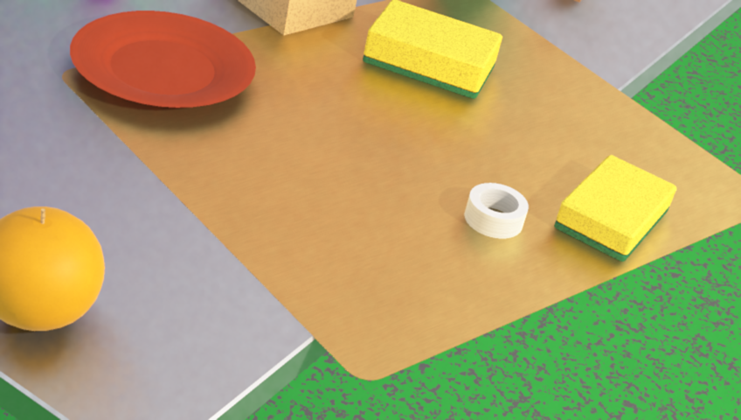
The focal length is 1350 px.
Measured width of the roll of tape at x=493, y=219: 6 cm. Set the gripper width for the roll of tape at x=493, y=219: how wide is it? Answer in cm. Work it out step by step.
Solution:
Real size ≈ 6.0 cm (from the question)
No estimate is needed, so the answer is 6.0 cm.
